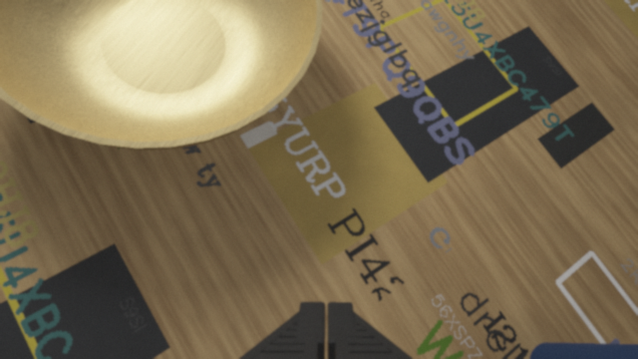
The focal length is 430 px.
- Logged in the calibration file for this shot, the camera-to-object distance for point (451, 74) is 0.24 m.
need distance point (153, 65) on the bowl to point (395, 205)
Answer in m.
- 0.134 metres
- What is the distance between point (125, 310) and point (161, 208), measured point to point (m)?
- 0.043 metres
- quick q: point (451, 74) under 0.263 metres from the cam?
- Yes
